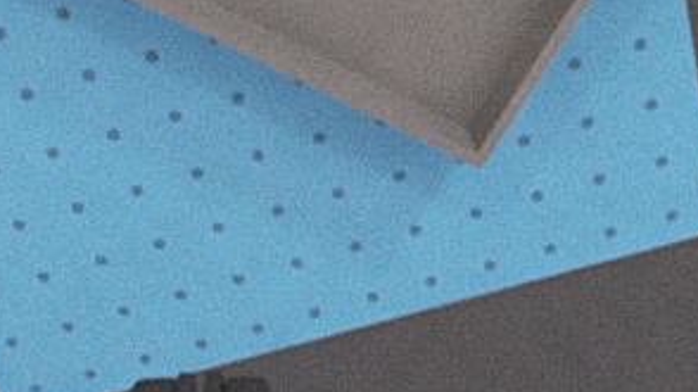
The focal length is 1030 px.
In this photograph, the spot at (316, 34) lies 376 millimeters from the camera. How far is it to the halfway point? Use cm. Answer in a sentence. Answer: Going by the figure you gave, it's 18.8 centimeters.
